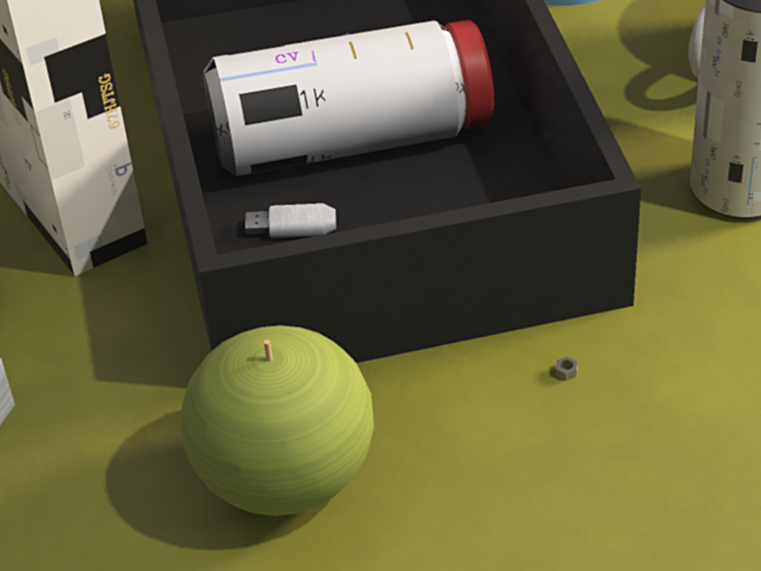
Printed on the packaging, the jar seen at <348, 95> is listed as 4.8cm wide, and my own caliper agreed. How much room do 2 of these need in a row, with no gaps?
9.6cm
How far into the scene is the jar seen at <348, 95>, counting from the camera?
70.1cm
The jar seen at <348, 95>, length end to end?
11.5cm
